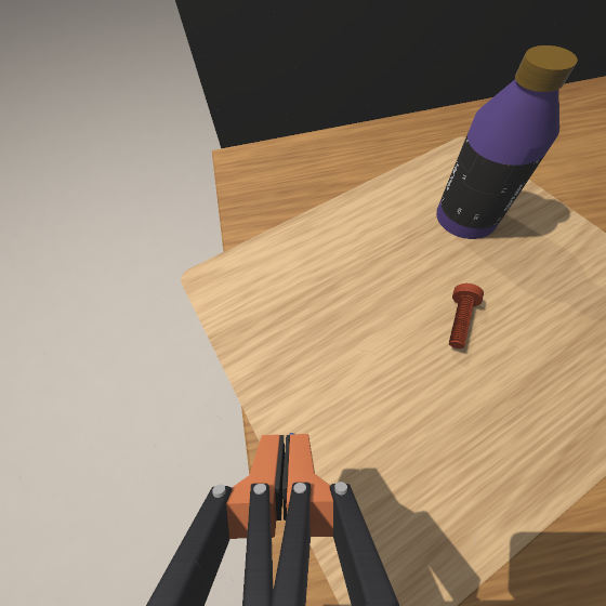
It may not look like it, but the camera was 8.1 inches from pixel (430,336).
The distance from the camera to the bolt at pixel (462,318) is 7.7 inches.
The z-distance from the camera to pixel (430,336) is 8.1 inches.
